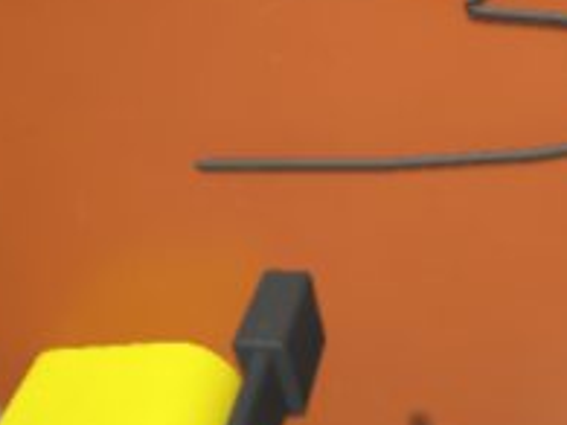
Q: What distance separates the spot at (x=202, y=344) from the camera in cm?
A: 33.4 cm.
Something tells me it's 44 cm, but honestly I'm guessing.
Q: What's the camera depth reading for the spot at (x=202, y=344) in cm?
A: 33.4 cm.
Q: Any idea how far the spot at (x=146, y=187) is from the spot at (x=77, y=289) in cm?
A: 8.2 cm.
